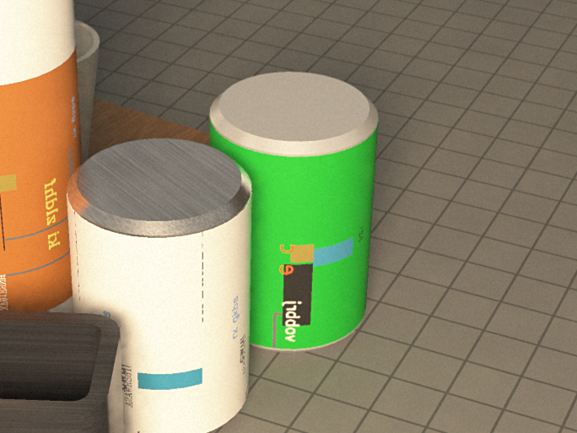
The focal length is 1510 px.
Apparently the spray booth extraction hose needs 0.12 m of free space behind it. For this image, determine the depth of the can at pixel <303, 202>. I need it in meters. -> 0.646 m.
